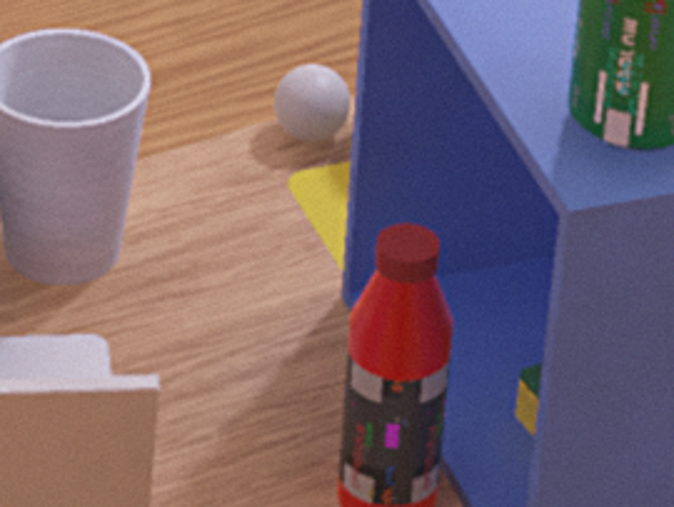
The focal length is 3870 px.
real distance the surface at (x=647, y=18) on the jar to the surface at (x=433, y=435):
0.3 m
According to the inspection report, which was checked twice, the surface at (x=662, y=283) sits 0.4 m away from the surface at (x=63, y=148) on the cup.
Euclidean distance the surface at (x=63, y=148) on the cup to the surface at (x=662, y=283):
0.4 m
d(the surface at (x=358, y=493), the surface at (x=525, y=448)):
0.1 m
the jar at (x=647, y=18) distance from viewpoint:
1.9 m
